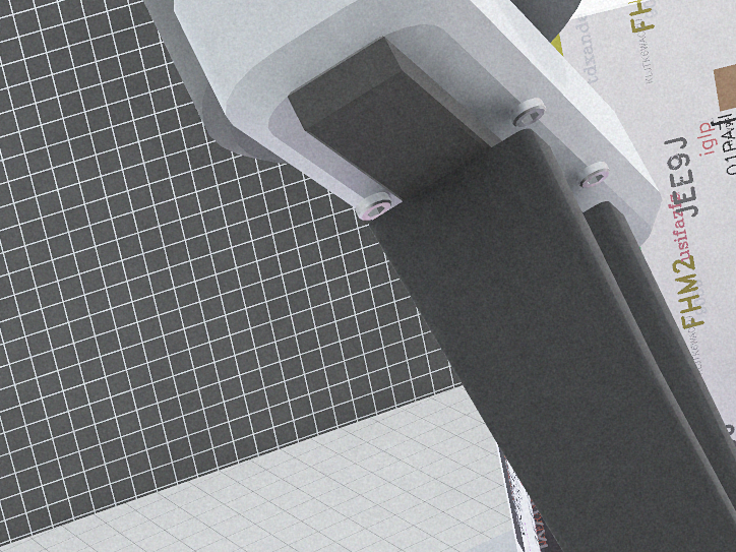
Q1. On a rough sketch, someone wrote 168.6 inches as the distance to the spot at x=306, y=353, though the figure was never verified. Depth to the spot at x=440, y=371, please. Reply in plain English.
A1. Looks like 130.3 inches.

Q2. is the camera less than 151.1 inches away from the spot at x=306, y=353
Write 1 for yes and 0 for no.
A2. 1

